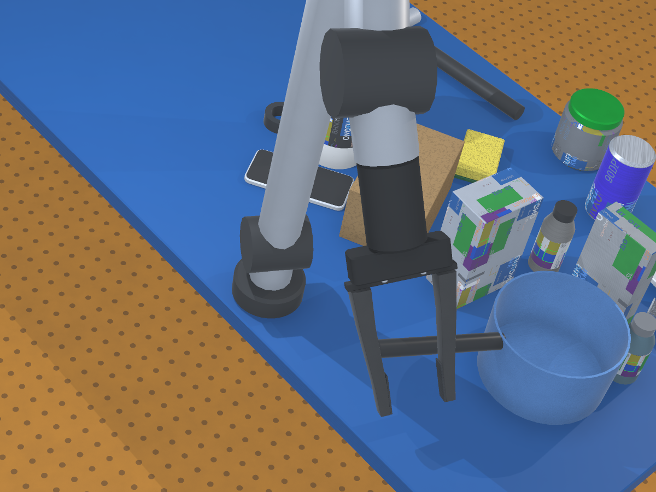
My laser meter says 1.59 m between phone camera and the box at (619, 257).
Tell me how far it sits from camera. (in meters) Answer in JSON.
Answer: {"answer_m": 1.59}
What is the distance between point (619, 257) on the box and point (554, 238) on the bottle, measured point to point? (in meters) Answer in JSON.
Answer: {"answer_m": 0.113}
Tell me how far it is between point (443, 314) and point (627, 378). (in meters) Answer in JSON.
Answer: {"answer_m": 0.604}
